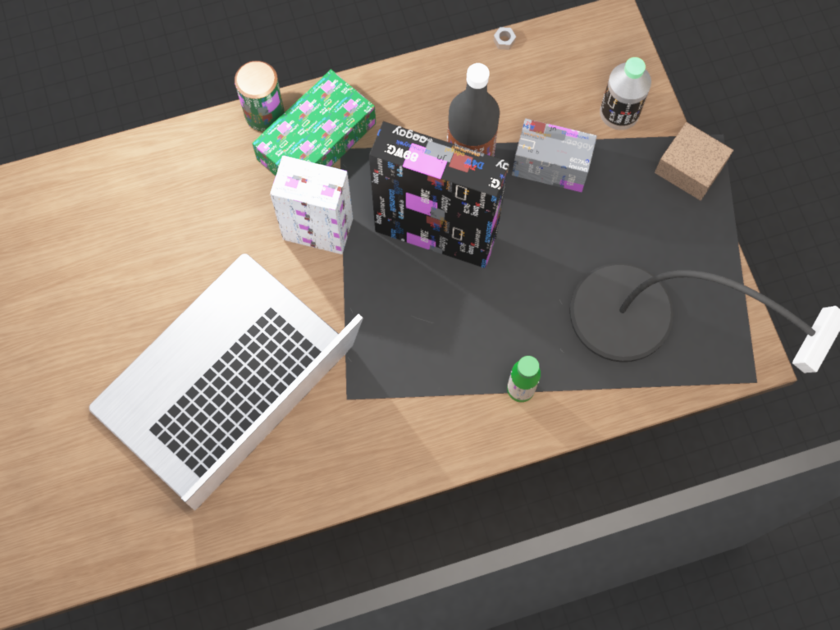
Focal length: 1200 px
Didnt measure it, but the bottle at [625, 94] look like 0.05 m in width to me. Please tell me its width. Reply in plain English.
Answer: The bottle at [625, 94] measures 0.06 m across.
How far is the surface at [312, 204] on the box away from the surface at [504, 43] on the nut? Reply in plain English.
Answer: In the real scene, the surface at [312, 204] on the box and the surface at [504, 43] on the nut are separated by 0.5 m, point to point.
